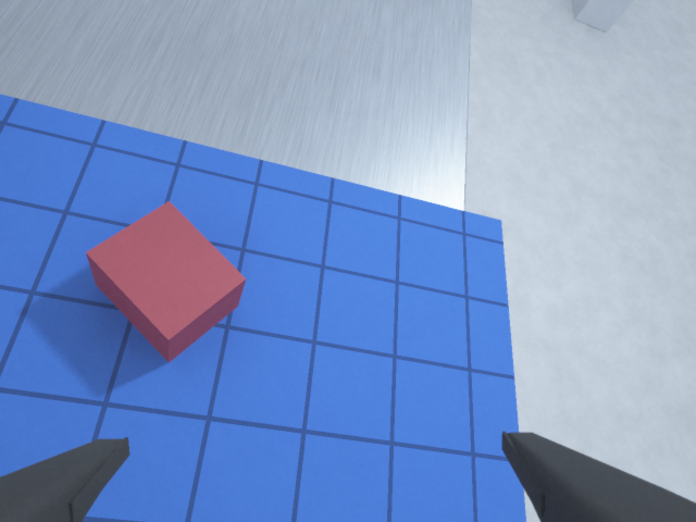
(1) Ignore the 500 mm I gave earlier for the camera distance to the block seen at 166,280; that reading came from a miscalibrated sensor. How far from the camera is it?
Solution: about 237 mm
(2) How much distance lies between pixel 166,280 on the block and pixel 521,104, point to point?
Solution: about 1585 mm
